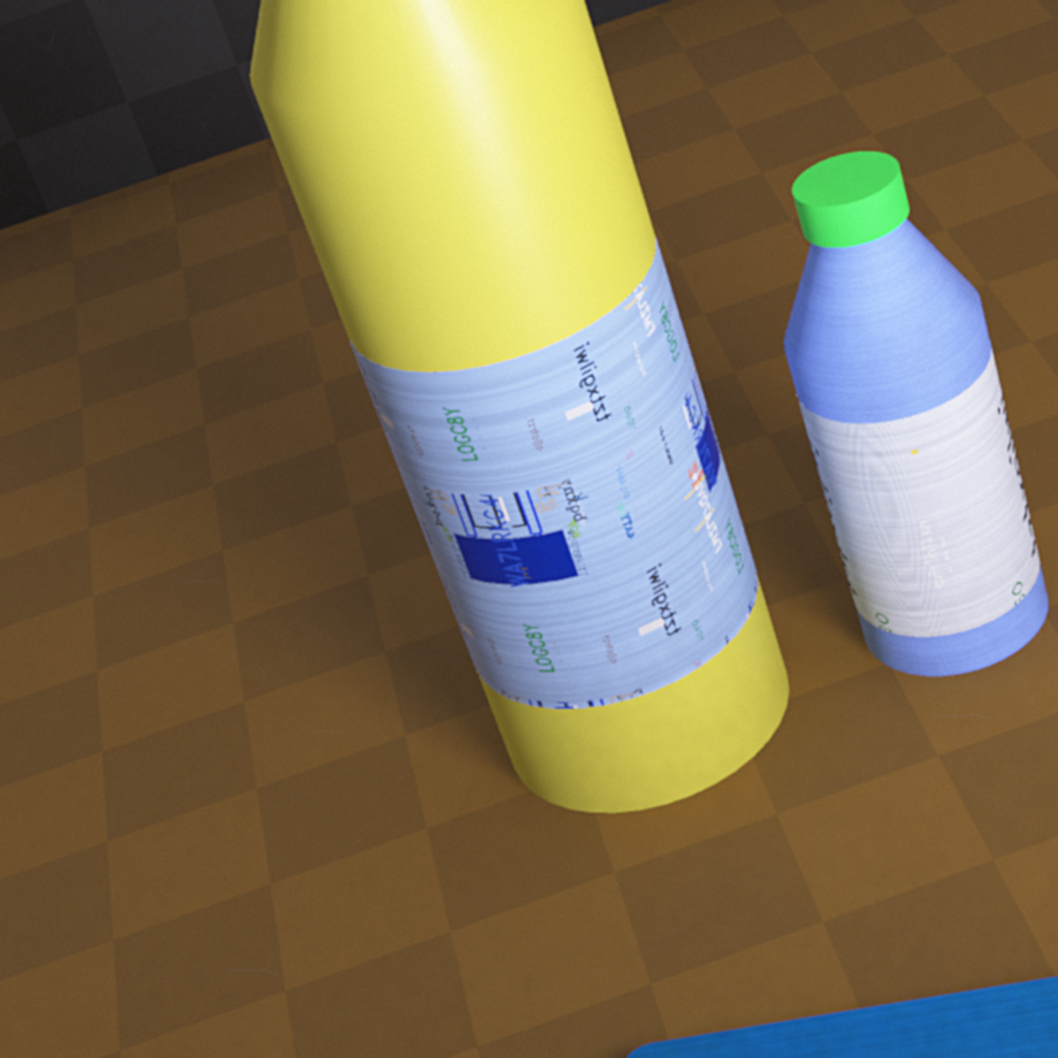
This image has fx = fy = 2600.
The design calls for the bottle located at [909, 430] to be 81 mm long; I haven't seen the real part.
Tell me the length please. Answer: about 159 mm
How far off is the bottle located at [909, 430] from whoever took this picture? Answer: about 725 mm
